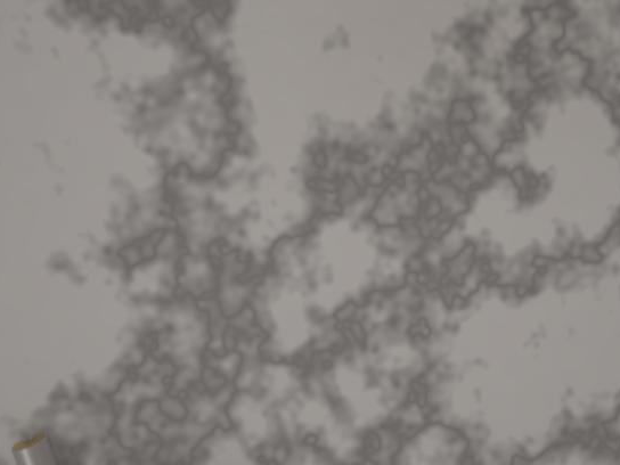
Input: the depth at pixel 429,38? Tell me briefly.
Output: Estimated at 8.6 inches.
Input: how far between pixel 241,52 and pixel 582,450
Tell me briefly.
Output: Estimated: 7 inches.
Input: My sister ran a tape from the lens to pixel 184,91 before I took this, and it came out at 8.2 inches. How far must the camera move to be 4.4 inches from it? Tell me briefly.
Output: That would be 3.8 inches.
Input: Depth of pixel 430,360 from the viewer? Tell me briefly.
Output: The depth is 8.9 inches.
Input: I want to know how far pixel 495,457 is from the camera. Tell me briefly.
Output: The camera is 9.1 inches from pixel 495,457.
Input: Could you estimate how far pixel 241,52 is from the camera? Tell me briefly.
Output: The camera is 8.3 inches from pixel 241,52.
